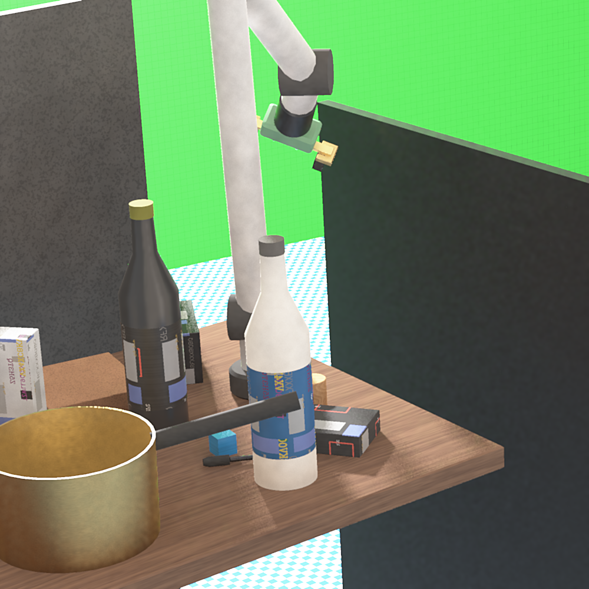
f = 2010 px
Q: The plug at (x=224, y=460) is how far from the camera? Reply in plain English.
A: 2.4m.
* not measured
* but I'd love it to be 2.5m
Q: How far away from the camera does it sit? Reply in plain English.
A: 2.4m from the camera.
